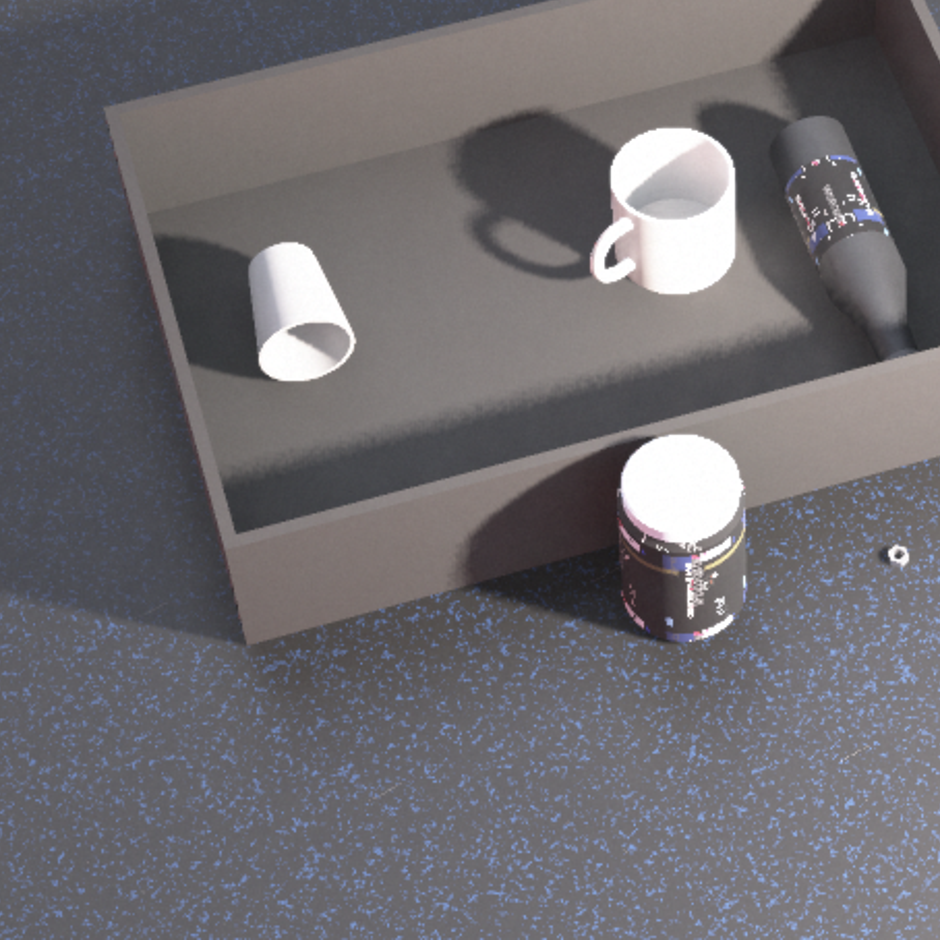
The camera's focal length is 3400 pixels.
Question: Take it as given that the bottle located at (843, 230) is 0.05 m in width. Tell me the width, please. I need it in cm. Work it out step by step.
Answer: Physical size ≈ 5.0 cm (from the question)
Answer: 5.0 cm
